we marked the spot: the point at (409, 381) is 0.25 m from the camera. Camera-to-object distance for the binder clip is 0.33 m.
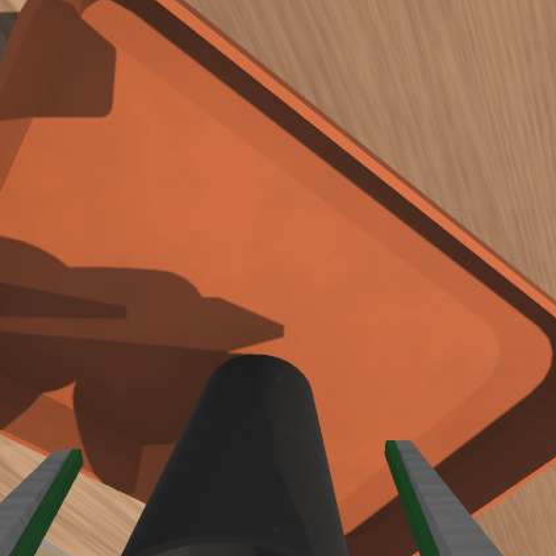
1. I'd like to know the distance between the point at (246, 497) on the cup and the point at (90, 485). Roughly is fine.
0.21 m
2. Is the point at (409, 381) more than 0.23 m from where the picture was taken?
yes
